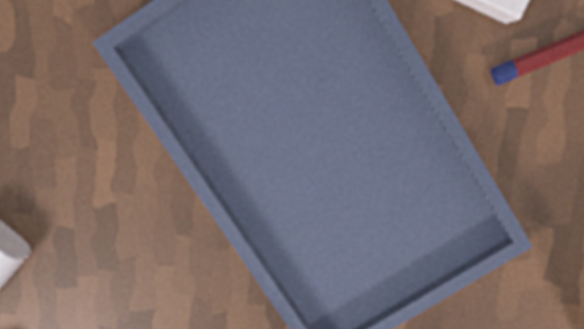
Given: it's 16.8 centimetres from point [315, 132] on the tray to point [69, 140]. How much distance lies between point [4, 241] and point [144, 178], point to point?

approximately 10.1 centimetres

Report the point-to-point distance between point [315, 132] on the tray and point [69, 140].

16.8 centimetres

